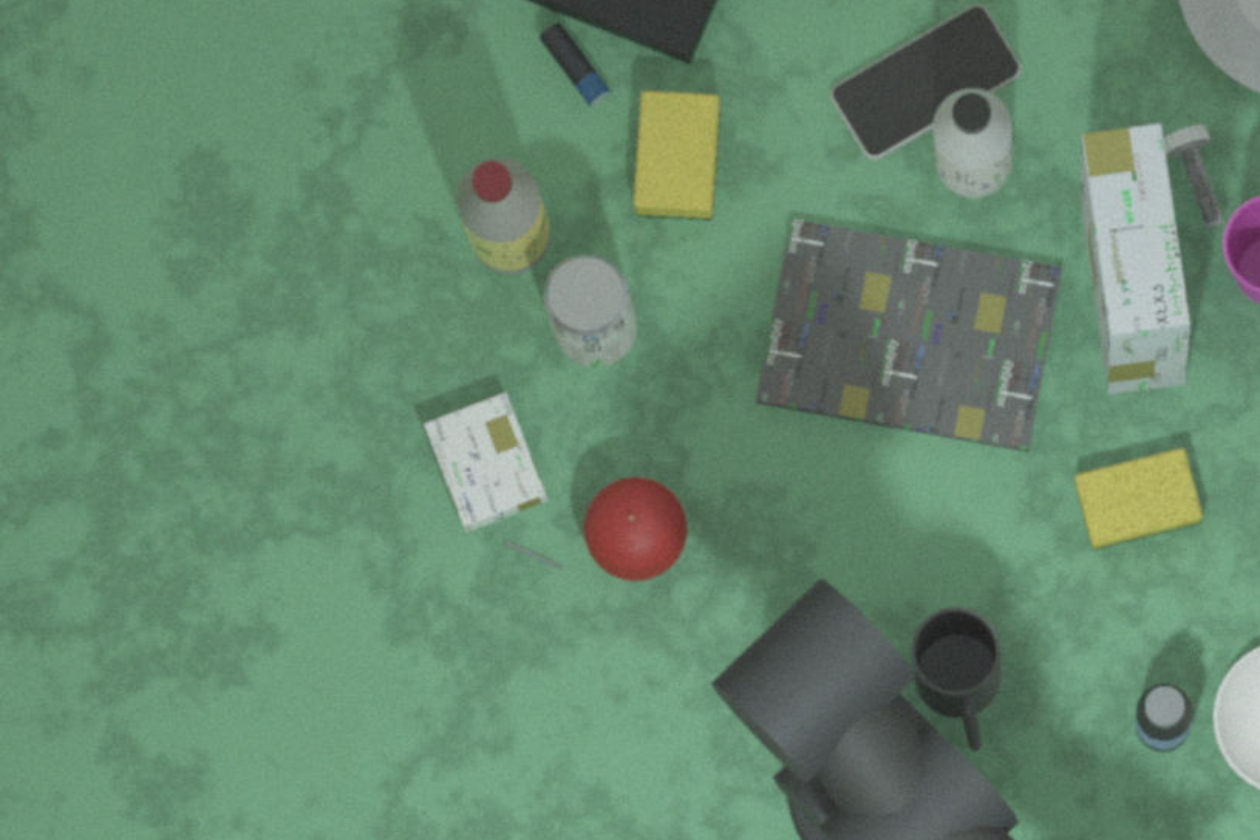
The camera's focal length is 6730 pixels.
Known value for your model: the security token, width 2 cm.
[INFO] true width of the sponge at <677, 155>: 6 cm.
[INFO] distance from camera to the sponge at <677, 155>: 532 cm.
